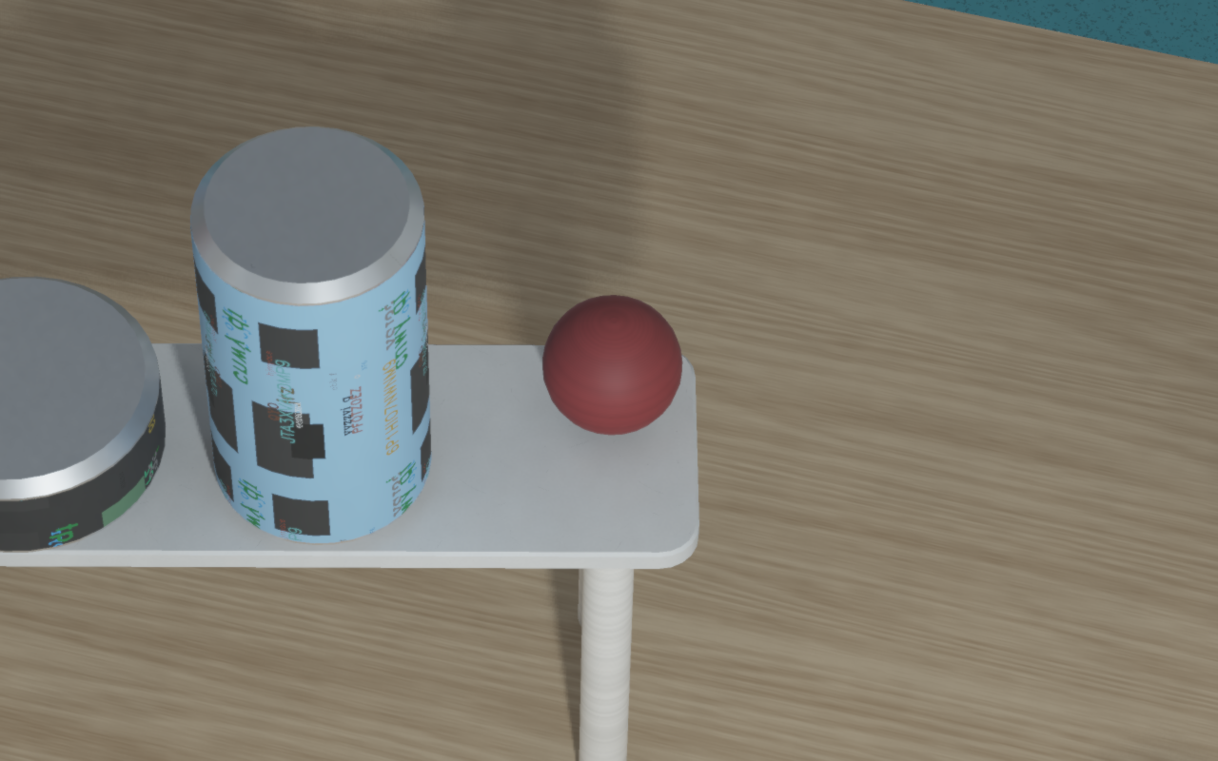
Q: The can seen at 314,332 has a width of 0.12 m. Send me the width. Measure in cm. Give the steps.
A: True size = 12.0 cm (your figure)
Answer: 12.0 cm
